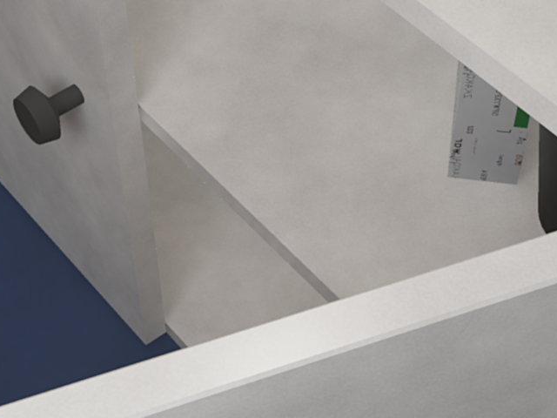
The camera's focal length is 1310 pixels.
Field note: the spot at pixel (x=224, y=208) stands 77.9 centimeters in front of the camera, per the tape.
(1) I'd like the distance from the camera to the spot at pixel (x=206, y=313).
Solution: Approximately 73.1 centimeters.
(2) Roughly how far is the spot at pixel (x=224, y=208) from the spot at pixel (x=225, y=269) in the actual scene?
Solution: Approximately 4.5 centimeters.
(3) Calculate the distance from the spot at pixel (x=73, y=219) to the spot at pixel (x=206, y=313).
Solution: Approximately 9.1 centimeters.
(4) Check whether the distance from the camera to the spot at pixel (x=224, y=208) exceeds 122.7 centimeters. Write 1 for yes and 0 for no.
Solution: 0
